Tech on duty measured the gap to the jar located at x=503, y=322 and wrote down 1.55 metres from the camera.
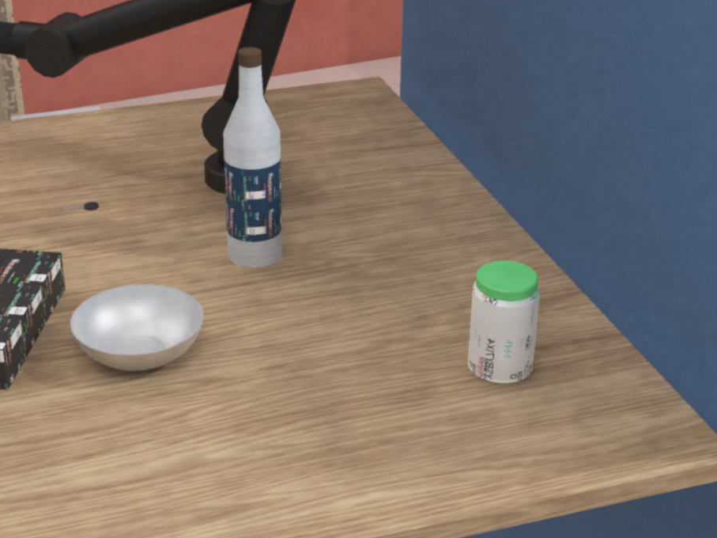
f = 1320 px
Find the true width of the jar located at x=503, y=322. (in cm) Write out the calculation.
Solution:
Depth = 155.0 cm (given)
Endpoints: (470, 319), (536, 325)
Span in the image = sqrt((536 - 470)^2 + (325 - 319)^2) = 66 px
True span = depth * span in the image / focal length = 155.0 * 66 / 1320 = 7.8 cm
